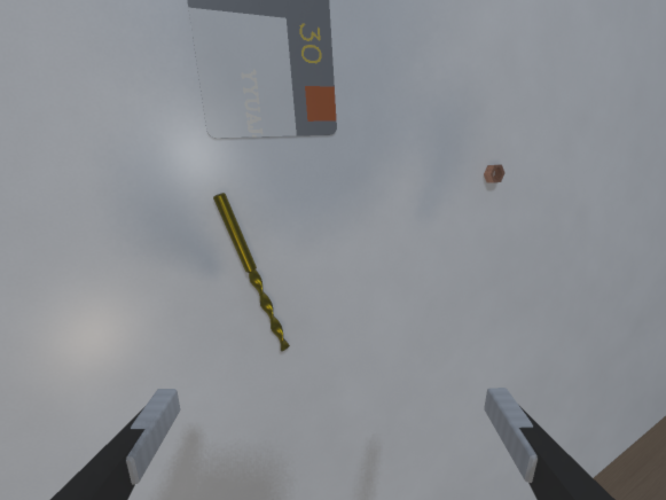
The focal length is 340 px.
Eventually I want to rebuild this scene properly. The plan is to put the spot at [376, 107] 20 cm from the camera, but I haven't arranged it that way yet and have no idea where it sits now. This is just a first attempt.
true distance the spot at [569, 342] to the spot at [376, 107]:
23 cm
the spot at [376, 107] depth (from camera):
15 cm
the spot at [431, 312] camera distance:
19 cm
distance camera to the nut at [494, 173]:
19 cm
